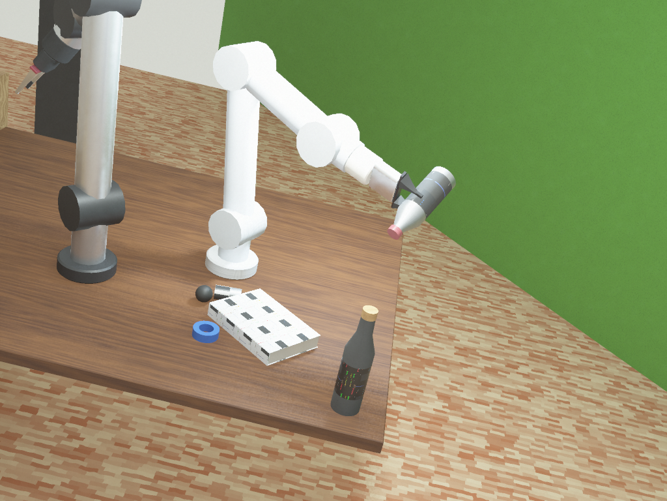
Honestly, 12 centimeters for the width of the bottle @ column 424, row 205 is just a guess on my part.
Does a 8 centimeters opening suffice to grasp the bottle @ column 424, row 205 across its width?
yes

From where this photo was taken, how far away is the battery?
186 centimeters

